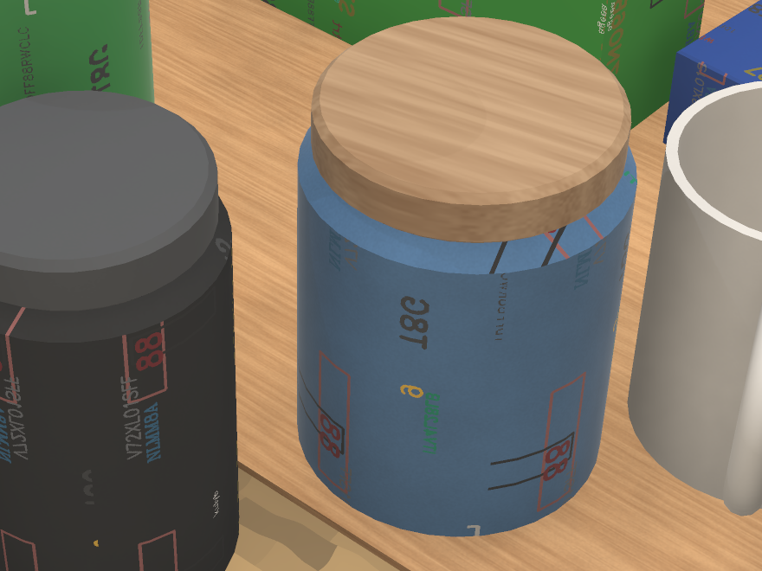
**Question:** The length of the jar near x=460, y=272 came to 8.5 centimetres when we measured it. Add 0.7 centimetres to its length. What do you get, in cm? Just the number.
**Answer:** 9.2

